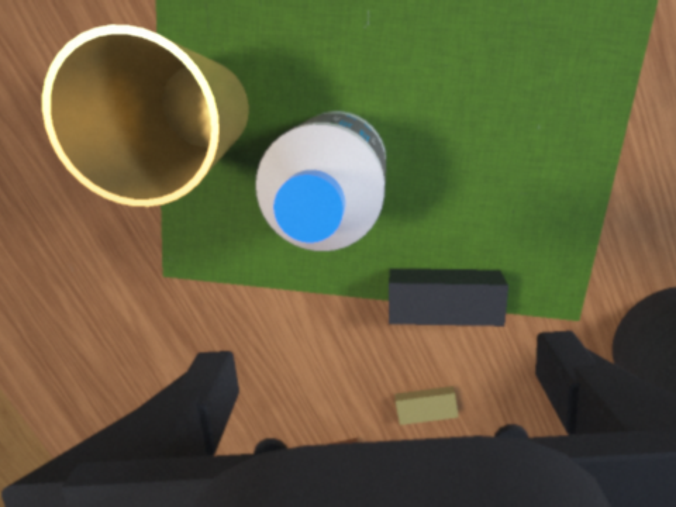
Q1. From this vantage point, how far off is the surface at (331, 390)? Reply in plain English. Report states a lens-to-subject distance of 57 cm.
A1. Based on your figure, 57 cm.

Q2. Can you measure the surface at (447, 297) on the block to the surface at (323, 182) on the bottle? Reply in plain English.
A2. Straight line: 21 cm.

